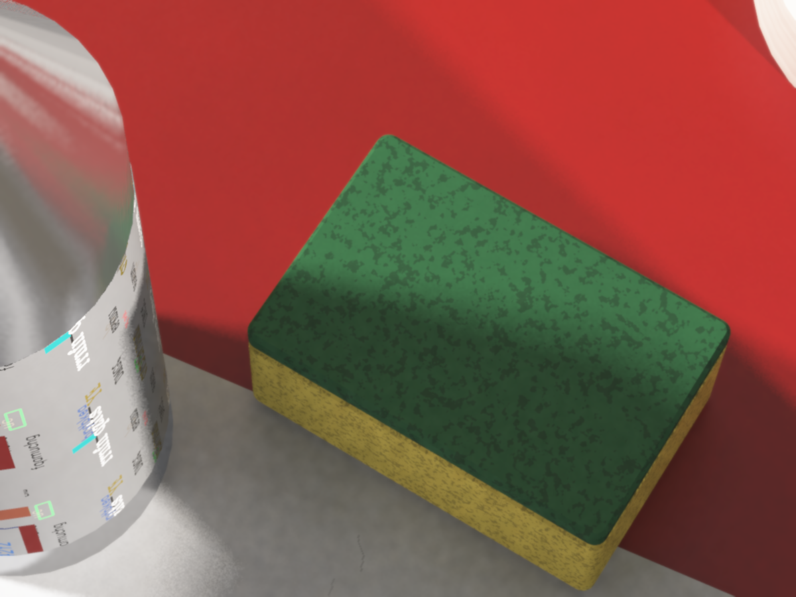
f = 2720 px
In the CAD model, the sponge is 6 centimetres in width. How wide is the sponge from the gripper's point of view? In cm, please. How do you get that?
Real size ≈ 6.0 cm (as stated)
There's nothing to calculate: the width is 6.0 cm.
